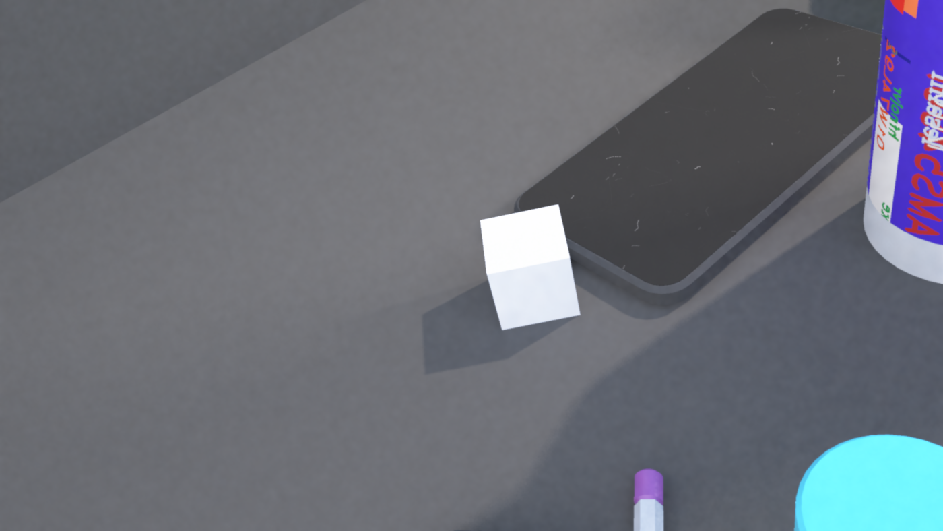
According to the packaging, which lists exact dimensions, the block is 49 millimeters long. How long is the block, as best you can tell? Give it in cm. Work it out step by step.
Actual span = 4.9 cm (as stated)
So the length is 4.9 cm.
